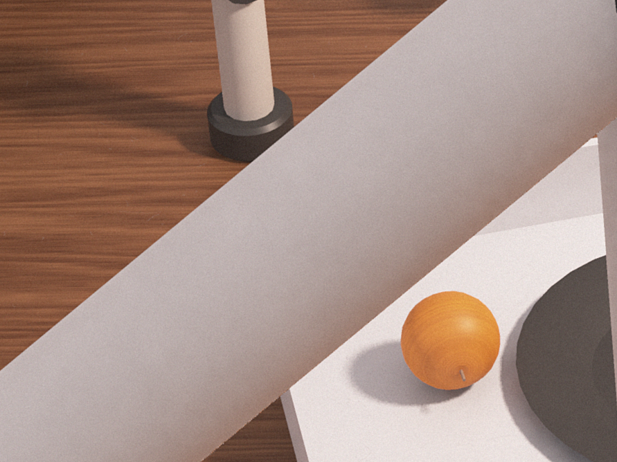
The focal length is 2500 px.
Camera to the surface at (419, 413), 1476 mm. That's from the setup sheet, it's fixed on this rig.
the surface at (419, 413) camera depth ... 1476 mm.
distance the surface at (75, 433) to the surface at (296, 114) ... 1012 mm.
